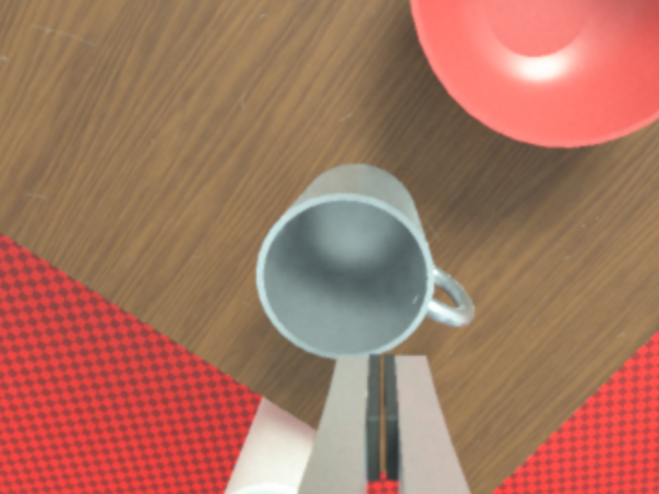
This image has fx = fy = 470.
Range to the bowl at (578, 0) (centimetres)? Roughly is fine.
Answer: roughly 26 centimeters
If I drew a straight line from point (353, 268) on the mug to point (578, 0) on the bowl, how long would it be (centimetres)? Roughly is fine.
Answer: roughly 21 centimeters
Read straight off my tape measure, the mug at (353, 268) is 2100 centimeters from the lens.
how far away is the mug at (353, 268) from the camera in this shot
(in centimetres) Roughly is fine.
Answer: That 2100 centimeters doesn't fit this picture. I'd estimate 32 centimeters.
